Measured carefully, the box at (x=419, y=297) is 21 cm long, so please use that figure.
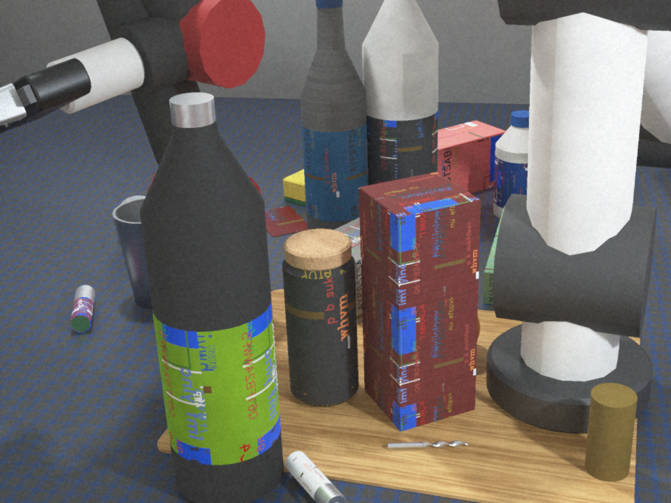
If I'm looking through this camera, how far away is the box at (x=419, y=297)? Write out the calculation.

Actual size ≈ 21.0 cm (your figure)
Edge pixels: (419, 175), (426, 423)
Size in pixels = √((426 - 419)² + (423 - 175)²) = 248 px
Focal length ≈ 990 px
Depth = focal length · actual size / size in pixels = 990 · 21.0 / 248 = 83.8 cm
